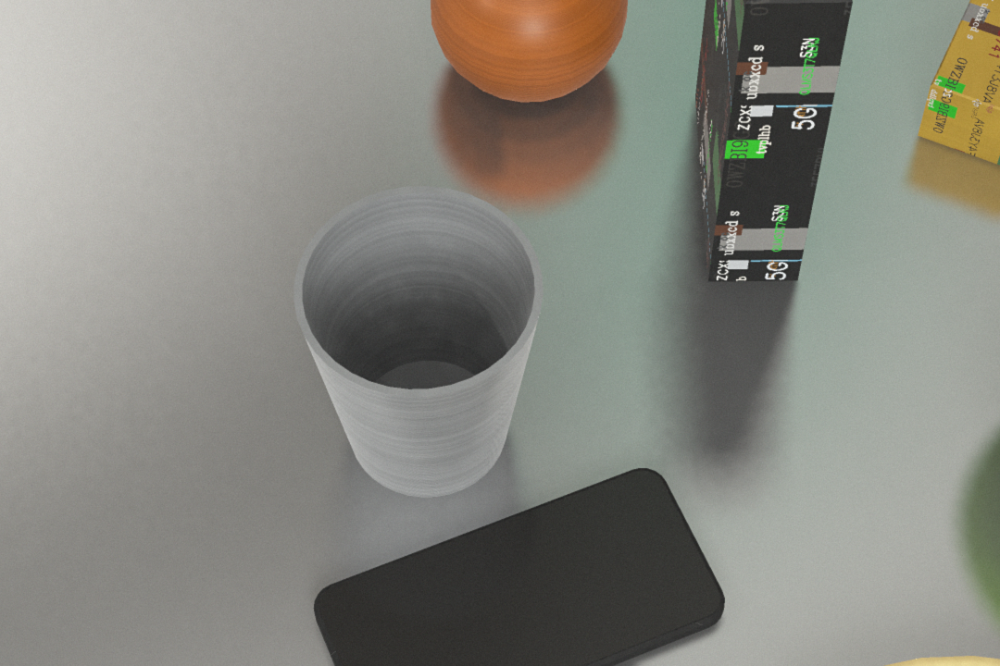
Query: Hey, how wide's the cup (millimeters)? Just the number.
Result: 84
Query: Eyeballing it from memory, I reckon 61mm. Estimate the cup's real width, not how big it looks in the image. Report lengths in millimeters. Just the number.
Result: 84
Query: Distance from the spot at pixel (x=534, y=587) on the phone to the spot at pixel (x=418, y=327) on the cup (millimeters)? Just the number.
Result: 116
